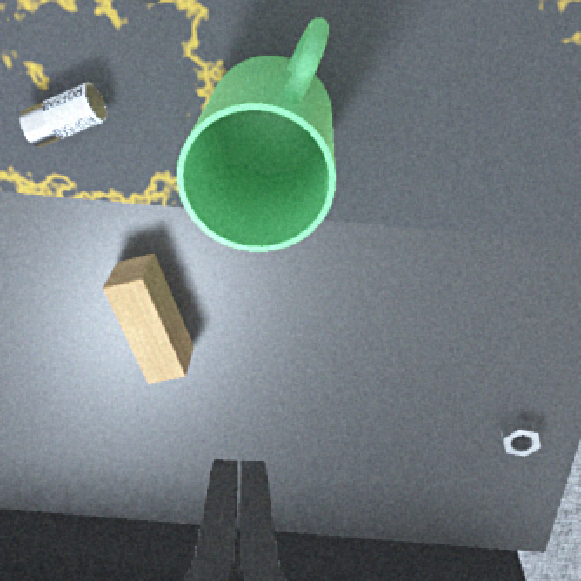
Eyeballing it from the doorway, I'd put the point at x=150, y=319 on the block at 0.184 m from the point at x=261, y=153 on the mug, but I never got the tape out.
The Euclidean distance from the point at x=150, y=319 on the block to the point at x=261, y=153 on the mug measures 0.142 m.
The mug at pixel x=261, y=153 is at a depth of 0.427 m.
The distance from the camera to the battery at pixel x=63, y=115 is 0.395 m.
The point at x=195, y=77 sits 0.406 m from the camera.
